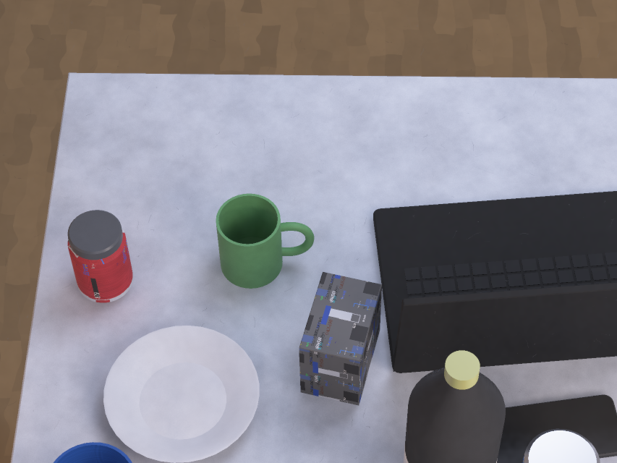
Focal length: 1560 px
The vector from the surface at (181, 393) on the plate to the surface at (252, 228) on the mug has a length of 0.7 feet.
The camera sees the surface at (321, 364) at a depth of 5.3 feet.
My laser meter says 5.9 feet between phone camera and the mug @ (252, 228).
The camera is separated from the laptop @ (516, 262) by 5.8 feet.
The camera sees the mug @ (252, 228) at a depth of 5.9 feet.
